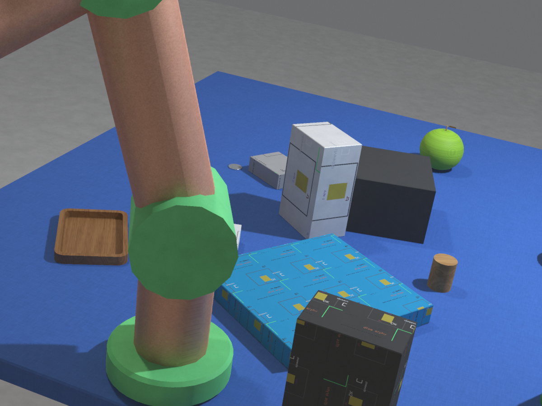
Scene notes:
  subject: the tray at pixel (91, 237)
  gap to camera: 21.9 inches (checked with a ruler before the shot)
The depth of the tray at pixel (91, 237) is 21.9 inches.
